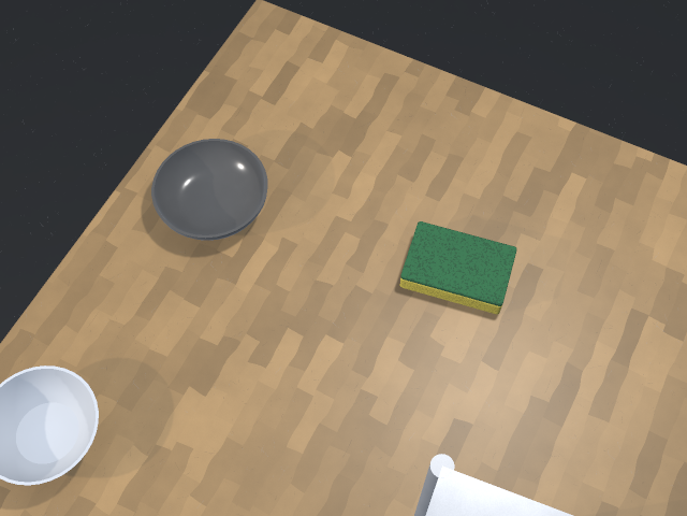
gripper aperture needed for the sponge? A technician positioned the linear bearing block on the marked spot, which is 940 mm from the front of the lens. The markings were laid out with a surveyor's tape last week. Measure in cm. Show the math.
Depth ~ 93.4 cm
Endpoints: (449, 300), (467, 233)
Span in the image = sqrt((467 - 449)**2 + (300 - 233)**2) = 69 px
Focal length ~ 870 px
Physical span = depth * span in the image / focal length = 93.4 * 69 / 870 = 7.4 cm
